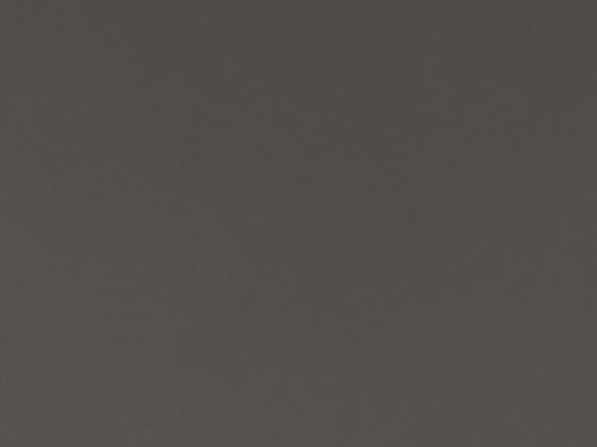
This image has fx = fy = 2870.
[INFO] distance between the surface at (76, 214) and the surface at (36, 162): 0.008 m
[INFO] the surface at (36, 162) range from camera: 0.333 m
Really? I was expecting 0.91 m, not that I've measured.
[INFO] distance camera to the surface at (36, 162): 0.333 m
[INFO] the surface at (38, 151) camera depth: 0.332 m
